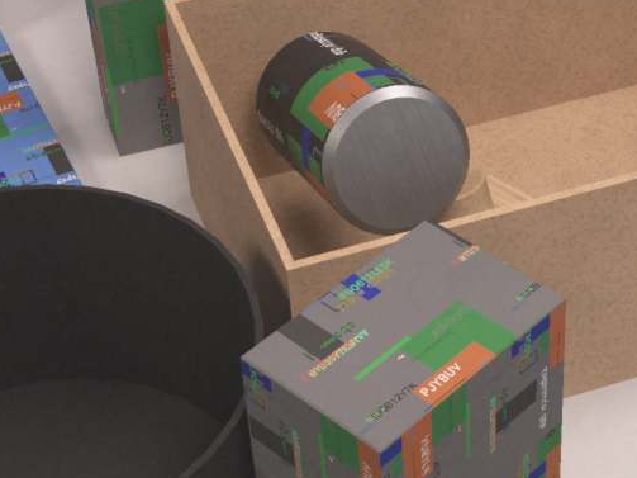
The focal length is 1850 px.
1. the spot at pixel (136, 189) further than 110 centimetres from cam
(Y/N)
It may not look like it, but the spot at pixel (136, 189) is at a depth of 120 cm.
Y
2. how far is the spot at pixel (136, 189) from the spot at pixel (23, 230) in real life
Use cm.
20.8 centimetres
